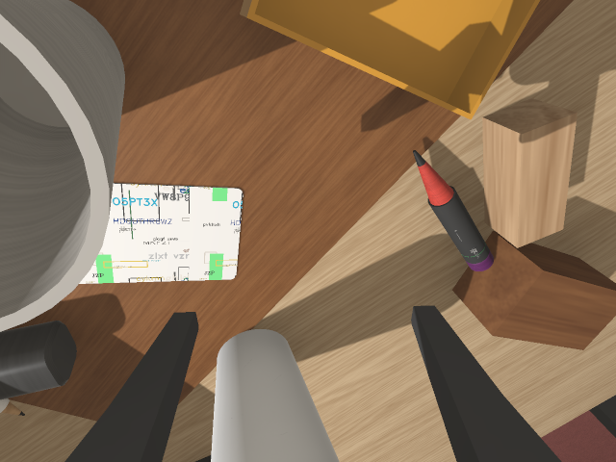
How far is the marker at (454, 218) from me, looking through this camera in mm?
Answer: around 210 millimeters
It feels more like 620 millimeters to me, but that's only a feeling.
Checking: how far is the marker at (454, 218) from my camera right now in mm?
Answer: around 210 millimeters
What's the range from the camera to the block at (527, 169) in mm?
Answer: around 191 millimeters
